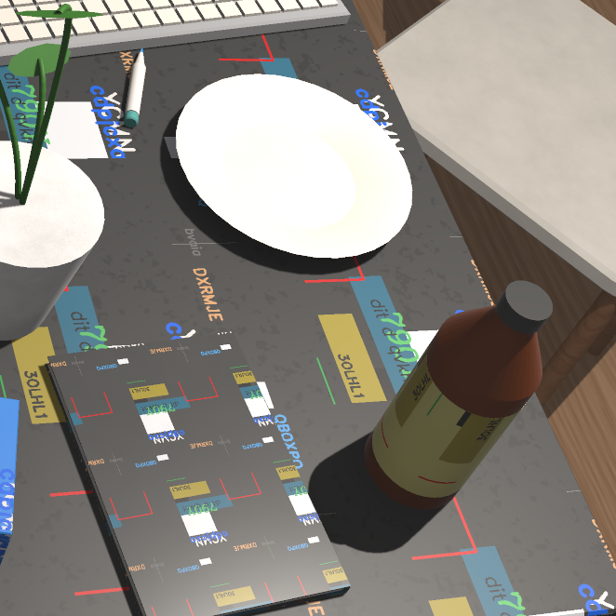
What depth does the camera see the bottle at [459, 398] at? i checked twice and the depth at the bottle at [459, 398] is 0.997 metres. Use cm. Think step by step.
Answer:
Distance ≈ 99.7 cm (as stated)
So the depth is 99.7 cm.
